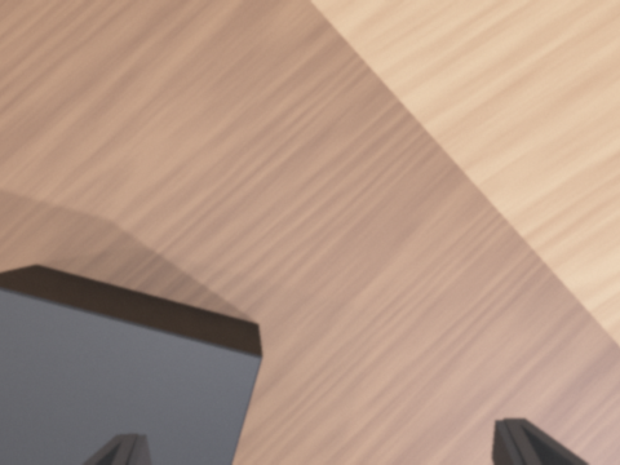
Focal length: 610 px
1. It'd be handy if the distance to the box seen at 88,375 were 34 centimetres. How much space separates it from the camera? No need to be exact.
The z-distance from the camera to the box seen at 88,375 is 20 centimetres.
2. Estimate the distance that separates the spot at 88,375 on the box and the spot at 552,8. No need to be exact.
The segment joining the spot at 88,375 on the box and the spot at 552,8 has a length of 25 centimetres.
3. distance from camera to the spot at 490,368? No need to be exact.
The z-distance from the camera to the spot at 490,368 is 28 centimetres.
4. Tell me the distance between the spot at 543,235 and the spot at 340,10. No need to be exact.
Going straight from the spot at 543,235 to the spot at 340,10 covers 14 centimetres.
